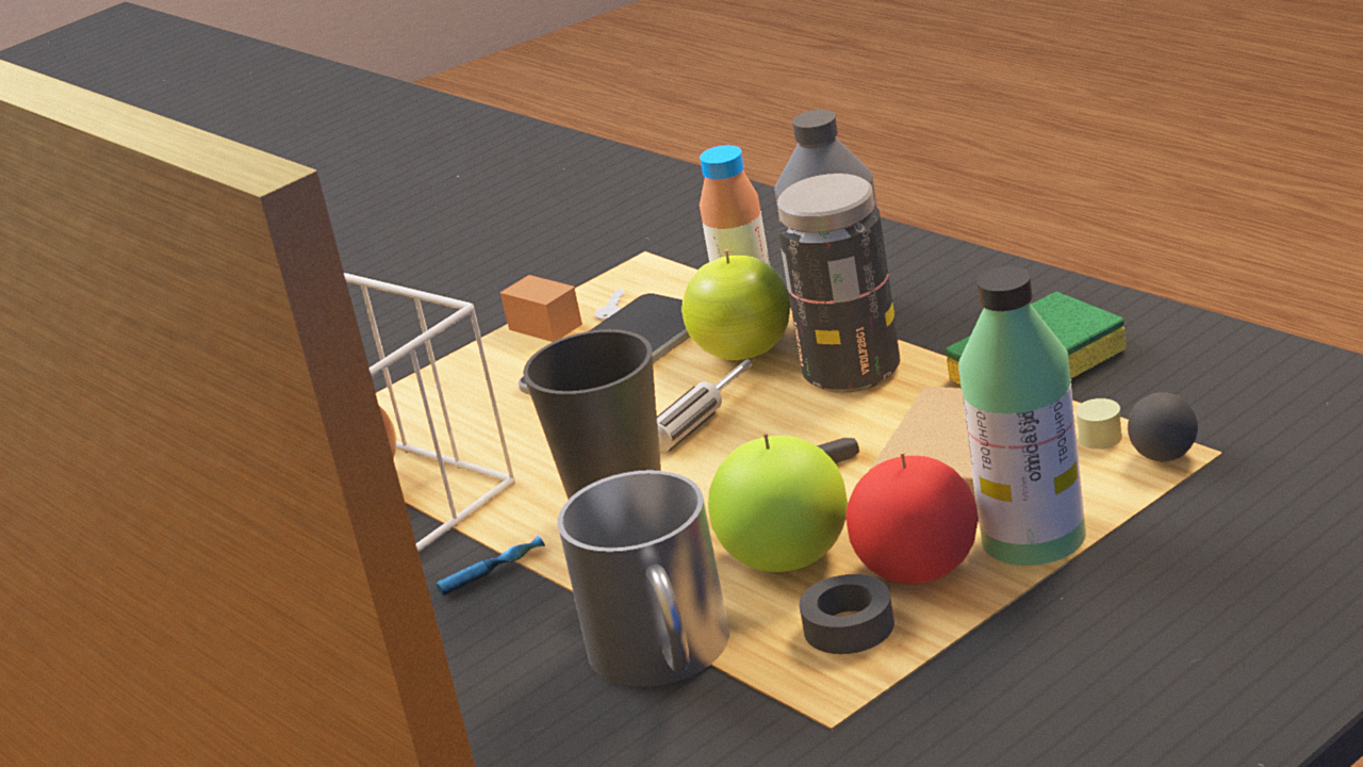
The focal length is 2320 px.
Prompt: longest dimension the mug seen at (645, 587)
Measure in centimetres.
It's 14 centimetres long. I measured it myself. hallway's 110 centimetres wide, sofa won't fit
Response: 14 centimetres

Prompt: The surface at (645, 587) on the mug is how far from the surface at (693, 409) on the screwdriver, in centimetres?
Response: 32 centimetres

